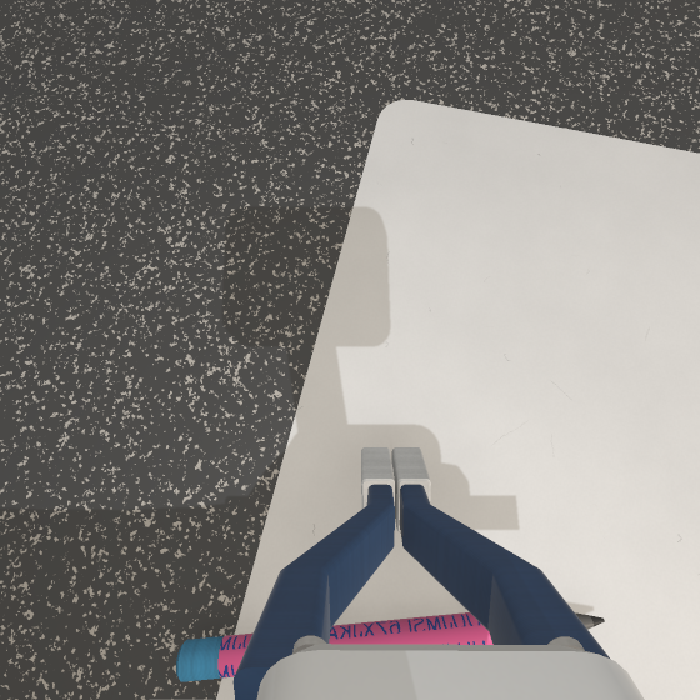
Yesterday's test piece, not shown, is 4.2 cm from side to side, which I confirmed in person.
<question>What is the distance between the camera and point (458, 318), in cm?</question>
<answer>15.4 cm</answer>
